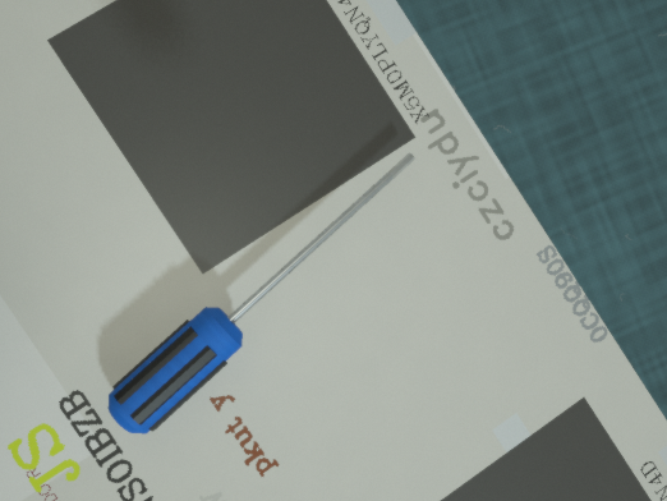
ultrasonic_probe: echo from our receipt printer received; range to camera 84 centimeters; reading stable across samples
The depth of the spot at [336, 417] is 22 centimeters.
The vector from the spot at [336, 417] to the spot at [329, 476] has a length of 2 centimeters.
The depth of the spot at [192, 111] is 22 centimeters.
